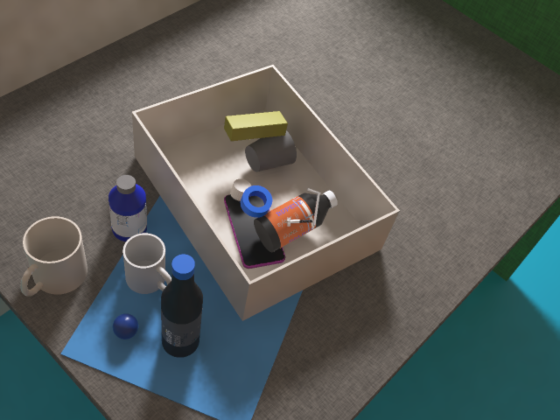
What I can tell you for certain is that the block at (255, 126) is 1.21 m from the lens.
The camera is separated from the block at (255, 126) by 1.21 m.
